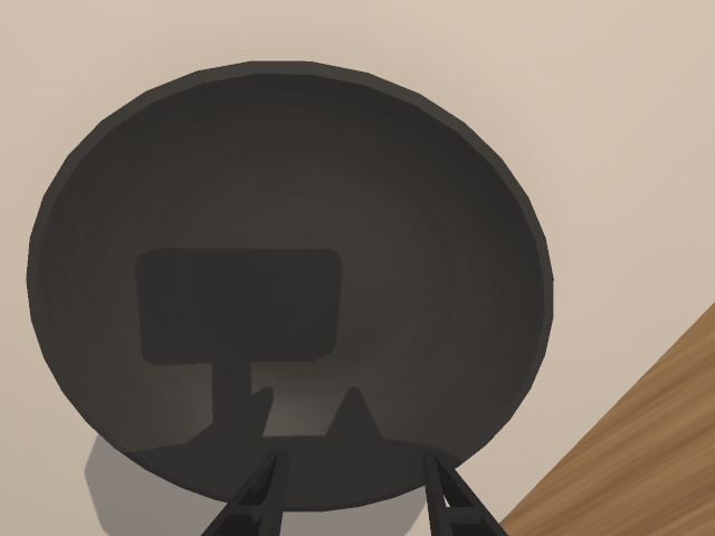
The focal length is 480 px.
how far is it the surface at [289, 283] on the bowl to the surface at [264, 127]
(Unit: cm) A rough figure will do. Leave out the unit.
6

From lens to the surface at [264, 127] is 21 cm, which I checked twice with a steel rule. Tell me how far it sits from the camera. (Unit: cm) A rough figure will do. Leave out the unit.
21

